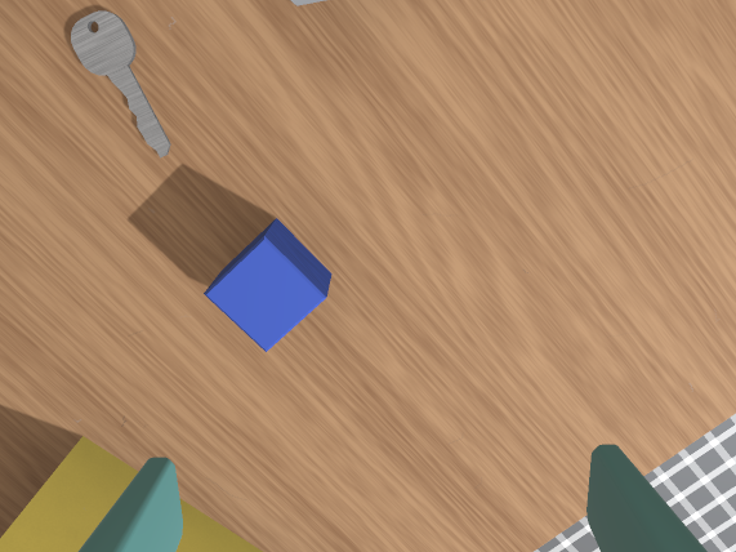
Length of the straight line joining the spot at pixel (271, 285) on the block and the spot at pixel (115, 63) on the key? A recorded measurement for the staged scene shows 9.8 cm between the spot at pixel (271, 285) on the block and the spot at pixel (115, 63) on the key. 9.8 cm
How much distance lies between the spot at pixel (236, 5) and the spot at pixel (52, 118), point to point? 8.1 cm
